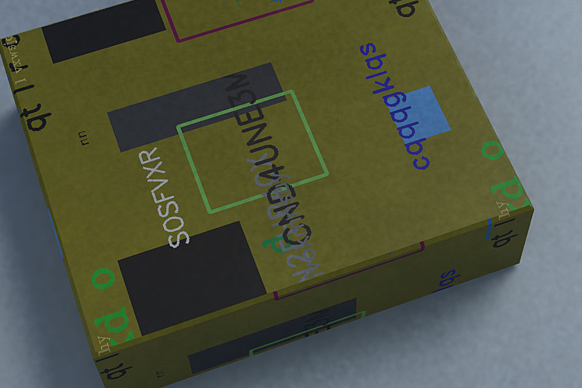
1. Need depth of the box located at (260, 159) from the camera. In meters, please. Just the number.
0.261
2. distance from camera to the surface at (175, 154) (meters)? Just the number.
0.262
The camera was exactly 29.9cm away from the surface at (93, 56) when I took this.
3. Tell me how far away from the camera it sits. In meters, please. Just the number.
0.299
